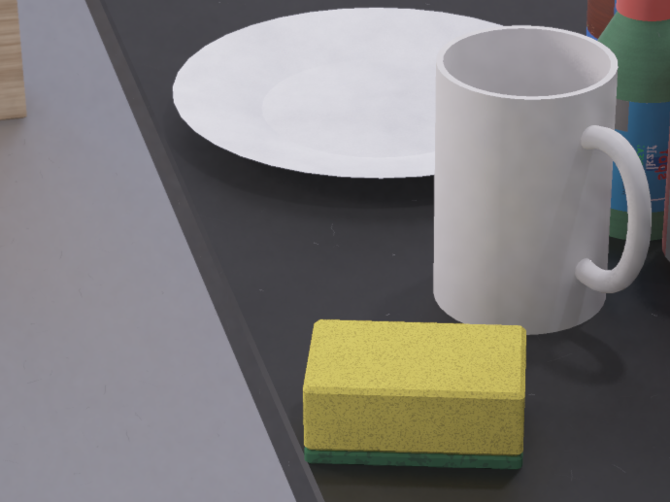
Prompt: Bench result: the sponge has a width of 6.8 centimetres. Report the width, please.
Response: 6.8 centimetres

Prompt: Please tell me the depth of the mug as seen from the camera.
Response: 79.8 centimetres

